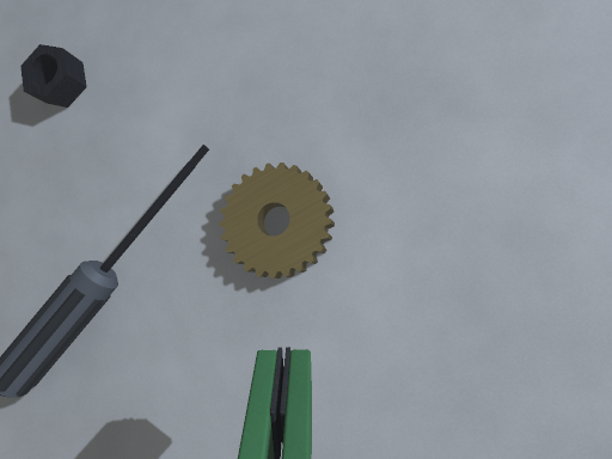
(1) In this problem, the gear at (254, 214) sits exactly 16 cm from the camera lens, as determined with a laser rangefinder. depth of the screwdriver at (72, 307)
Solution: 16.3 cm
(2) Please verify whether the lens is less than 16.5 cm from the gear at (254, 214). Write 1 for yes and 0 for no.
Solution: 1
